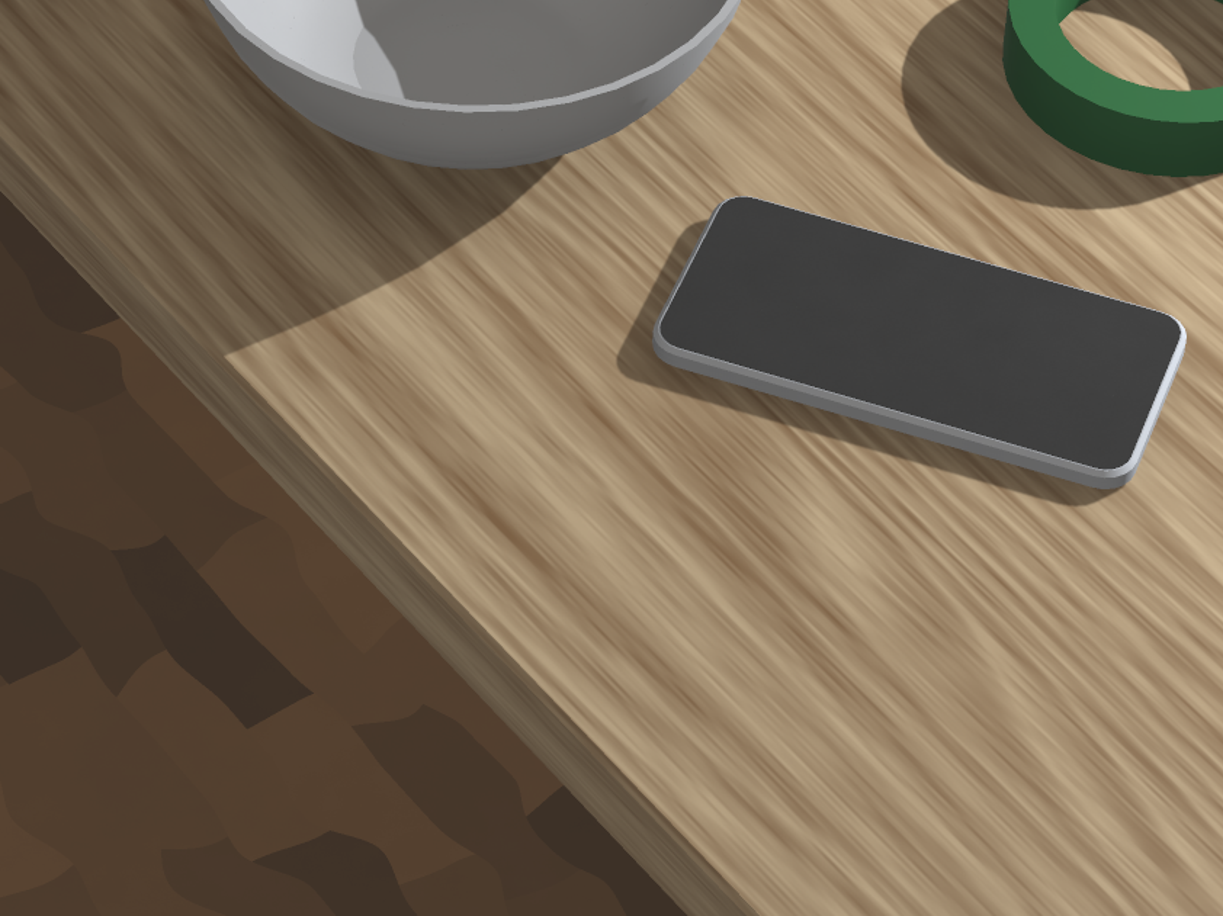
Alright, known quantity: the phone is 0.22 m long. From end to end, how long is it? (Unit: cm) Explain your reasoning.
Real size = 22.0 cm (from the question)
So the length is 22.0 cm.
